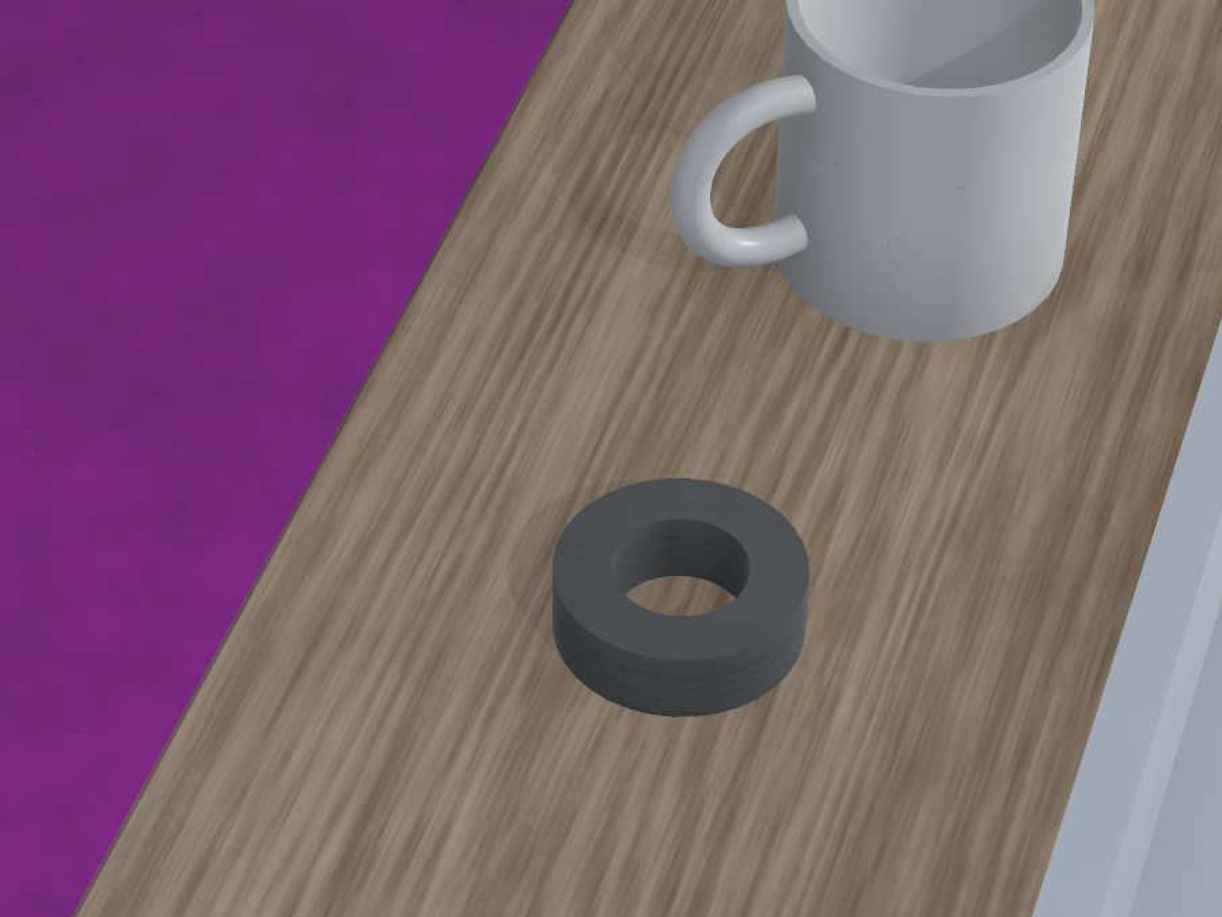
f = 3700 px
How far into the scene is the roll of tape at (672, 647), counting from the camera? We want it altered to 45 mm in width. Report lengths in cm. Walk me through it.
Physical size ≈ 5.9 cm
Opposite edges: (553, 597), (807, 597)
Size in pixels = 807 − 553 = 254 px
Depth = focal length × physical size / size in pixels = 3700 × 5.9 / 254 = 85.9 cm
